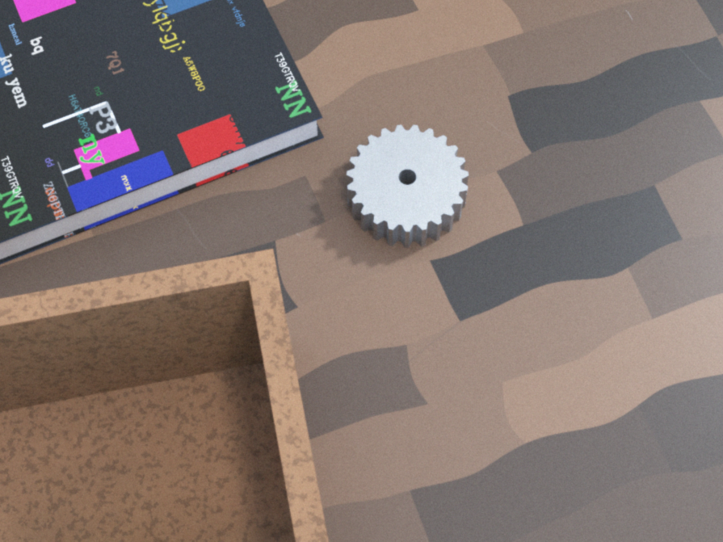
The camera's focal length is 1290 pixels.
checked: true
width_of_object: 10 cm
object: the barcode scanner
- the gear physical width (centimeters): 4
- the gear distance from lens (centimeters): 48
